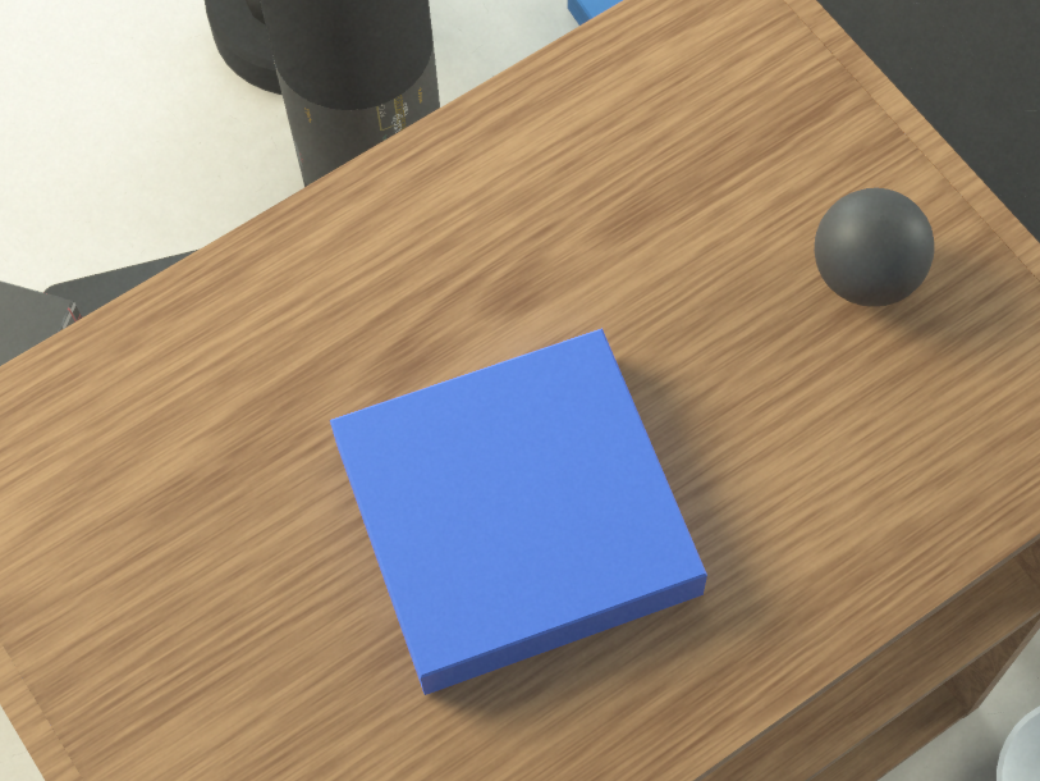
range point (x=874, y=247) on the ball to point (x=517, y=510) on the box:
15.5 cm.
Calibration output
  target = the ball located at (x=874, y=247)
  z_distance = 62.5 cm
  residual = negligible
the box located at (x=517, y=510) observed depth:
60.5 cm.
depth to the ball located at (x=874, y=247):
62.5 cm.
